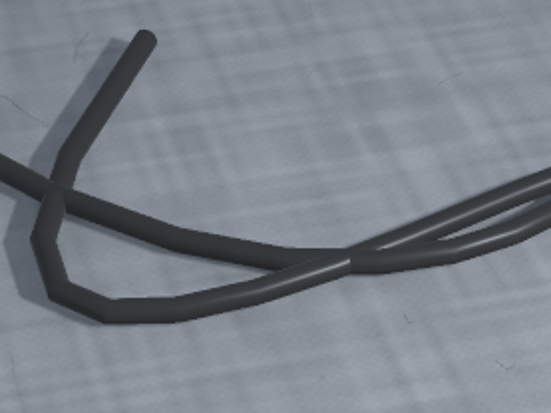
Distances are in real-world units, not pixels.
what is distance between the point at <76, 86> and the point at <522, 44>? 11 centimeters
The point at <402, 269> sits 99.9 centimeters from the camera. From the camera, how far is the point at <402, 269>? 99.9 centimeters
